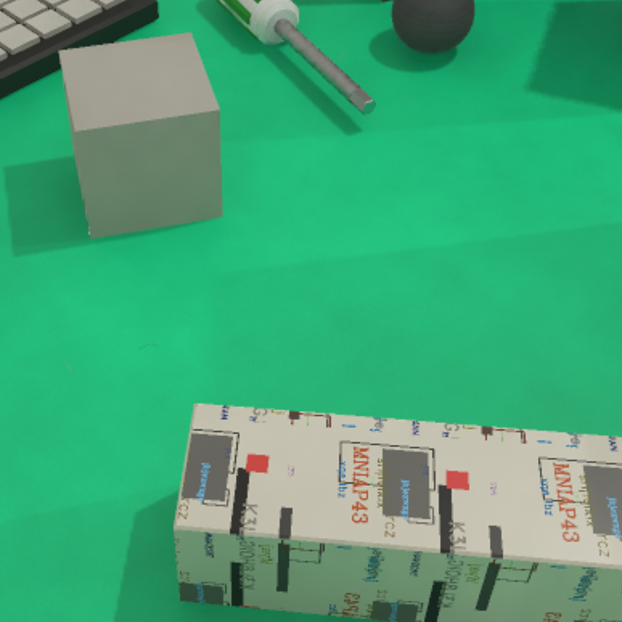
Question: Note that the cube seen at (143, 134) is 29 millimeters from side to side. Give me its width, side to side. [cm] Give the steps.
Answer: Physical size = 2.9 cm (as stated)
There's nothing to calculate: the width is 2.9 cm.
